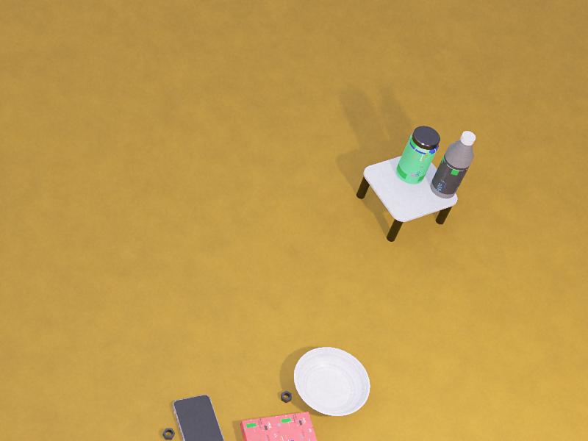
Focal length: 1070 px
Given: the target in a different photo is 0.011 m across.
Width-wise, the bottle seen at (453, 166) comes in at 0.06 m.
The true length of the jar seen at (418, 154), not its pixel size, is 0.14 m.
